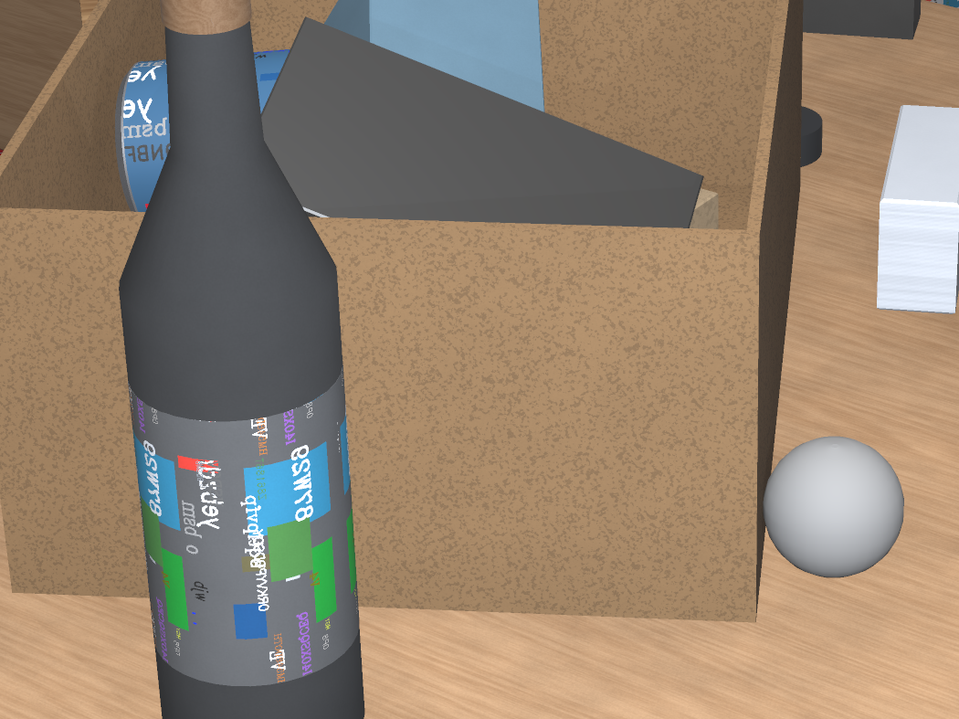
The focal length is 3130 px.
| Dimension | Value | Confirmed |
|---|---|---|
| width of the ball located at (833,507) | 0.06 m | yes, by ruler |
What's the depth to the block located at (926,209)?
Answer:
1.55 m
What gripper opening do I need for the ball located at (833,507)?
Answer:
0.06 m
